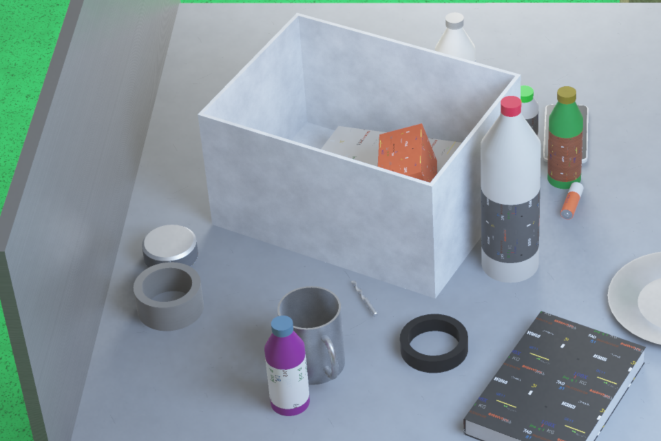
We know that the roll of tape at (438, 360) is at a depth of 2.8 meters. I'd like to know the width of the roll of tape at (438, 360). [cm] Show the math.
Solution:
Distance from the camera = 280.0 cm (from the question)
Opposite edges: (400, 343), (467, 343)
Apparent span = 467 - 400 = 67 px
Focal length ≈ 1890 px
True span = distance from the camera * apparent span / focal length = 280.0 * 67 / 1890 = 9.9 cm
